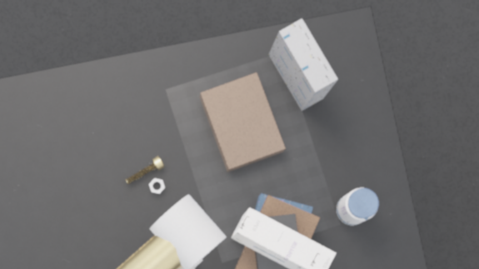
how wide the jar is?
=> 0.2 ft.
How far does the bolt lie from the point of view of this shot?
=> 8.7 ft.
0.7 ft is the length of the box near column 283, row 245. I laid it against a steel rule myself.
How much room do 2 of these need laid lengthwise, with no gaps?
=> 1.4 ft.
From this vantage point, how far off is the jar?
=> 8.6 ft.
